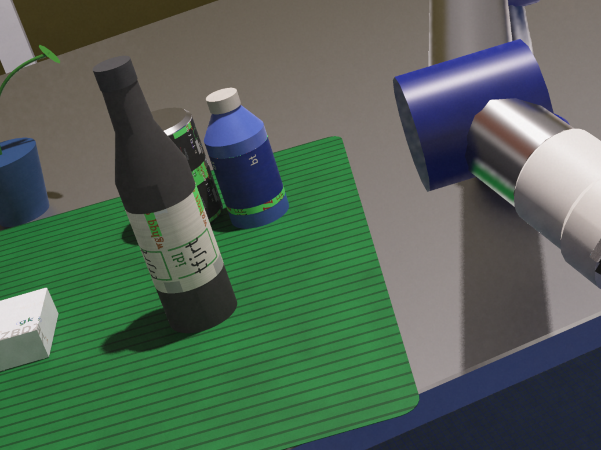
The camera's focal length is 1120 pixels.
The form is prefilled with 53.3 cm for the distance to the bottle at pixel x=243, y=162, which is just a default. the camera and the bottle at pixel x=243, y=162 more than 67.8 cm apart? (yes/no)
Yes
